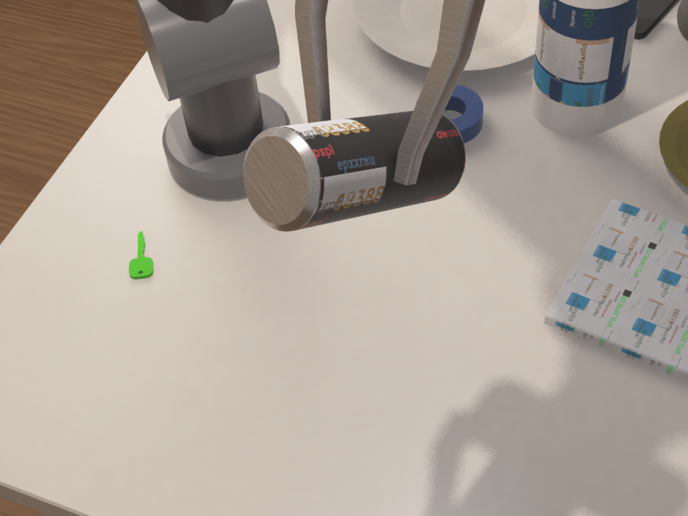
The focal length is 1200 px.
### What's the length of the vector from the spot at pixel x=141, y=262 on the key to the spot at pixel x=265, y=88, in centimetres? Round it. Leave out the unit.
25

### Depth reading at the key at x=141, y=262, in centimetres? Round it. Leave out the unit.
107

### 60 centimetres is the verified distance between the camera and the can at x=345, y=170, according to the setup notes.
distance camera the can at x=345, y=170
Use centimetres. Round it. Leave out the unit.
60

